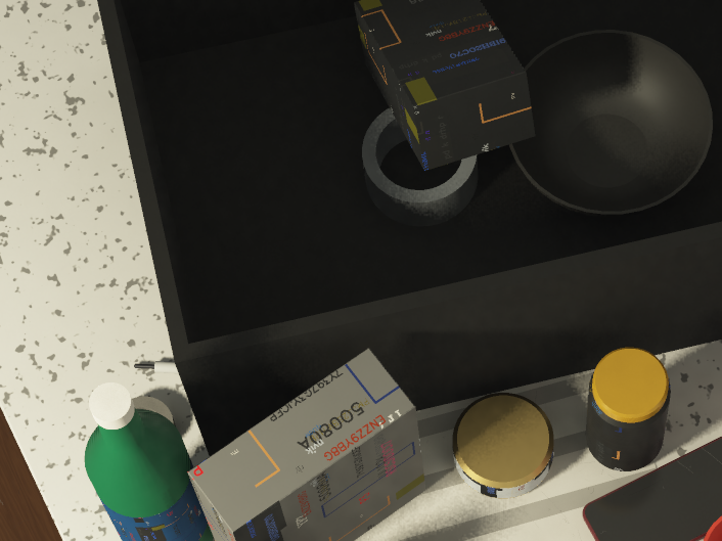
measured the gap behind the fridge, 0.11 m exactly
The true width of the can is 0.08 m.
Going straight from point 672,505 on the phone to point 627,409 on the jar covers 0.14 m.
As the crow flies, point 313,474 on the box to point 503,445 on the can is 0.23 m.
